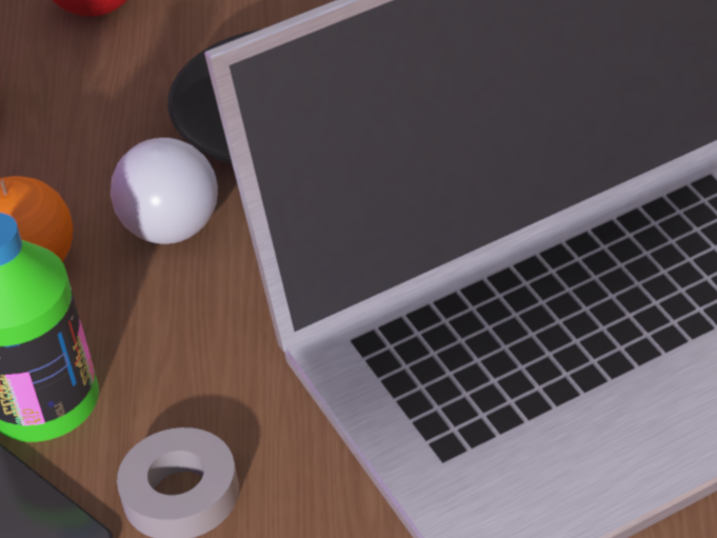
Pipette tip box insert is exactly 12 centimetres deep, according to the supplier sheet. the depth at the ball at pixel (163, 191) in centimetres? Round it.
123 centimetres

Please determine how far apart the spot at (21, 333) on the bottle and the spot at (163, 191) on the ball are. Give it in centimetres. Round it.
16 centimetres

